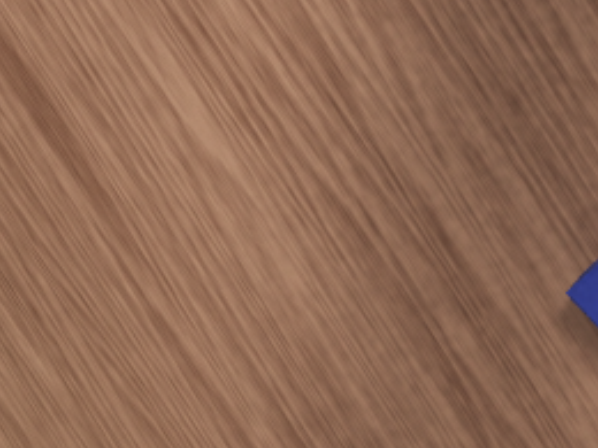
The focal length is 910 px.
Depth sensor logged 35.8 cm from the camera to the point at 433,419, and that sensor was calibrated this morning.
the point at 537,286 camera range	31.9 cm.
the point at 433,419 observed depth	35.8 cm.
